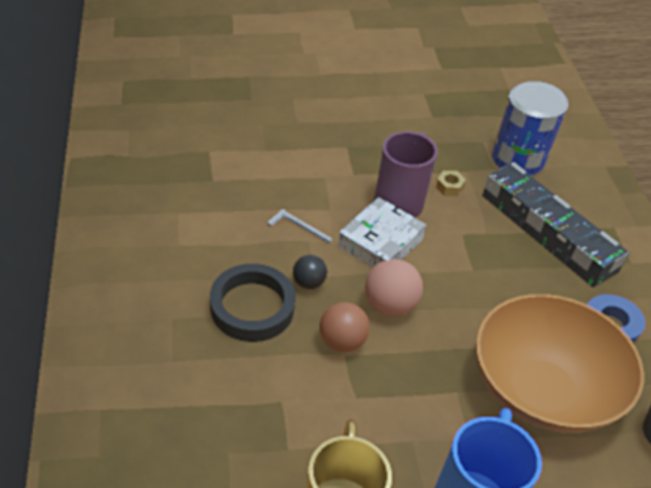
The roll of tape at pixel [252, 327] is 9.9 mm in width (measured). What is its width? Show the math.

9.9 mm can't be right, so I'll go by the picture.
Depth ≈ 95.4 cm
Opposite edges: (210, 302), (294, 302)
Size in the image = 294 - 210 = 84 px
Focal length ≈ 810 px
True size = depth * size in the image / focal length = 95.4 * 84 / 810 = 9.9 cm
